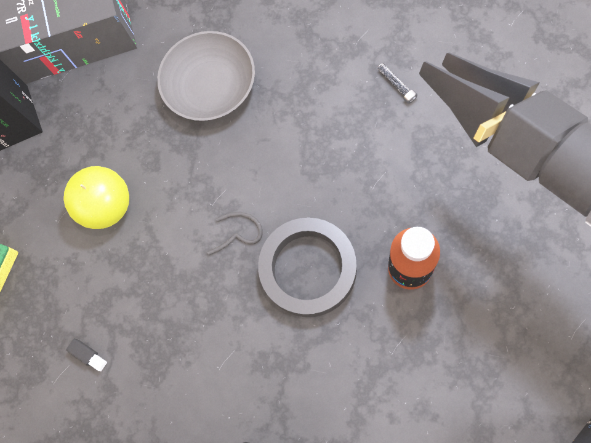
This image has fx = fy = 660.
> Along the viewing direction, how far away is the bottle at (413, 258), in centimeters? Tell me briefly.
Maybe 61.5 cm.
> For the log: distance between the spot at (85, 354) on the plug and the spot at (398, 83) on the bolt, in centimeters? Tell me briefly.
Somewhere around 46.6 cm.
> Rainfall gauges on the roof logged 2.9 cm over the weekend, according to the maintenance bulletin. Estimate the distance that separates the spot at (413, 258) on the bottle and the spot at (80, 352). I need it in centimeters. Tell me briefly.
Roughly 37.7 cm.
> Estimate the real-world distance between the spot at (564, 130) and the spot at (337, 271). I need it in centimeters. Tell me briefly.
About 31.1 cm apart.
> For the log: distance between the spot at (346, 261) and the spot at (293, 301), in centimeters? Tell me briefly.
7 cm or so.
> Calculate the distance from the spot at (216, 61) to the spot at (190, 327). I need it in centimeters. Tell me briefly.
Roughly 32.5 cm in a straight line.
